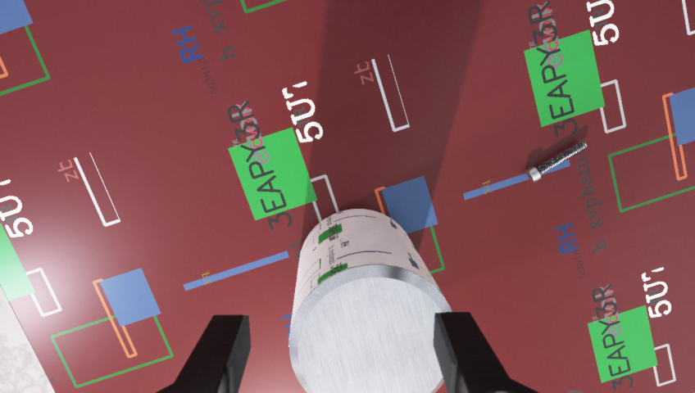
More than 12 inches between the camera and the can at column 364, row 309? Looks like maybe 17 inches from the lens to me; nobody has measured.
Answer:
No.
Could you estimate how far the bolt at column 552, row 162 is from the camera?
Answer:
12 inches or so.
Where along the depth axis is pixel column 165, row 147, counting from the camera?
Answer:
About 12 inches from the camera.
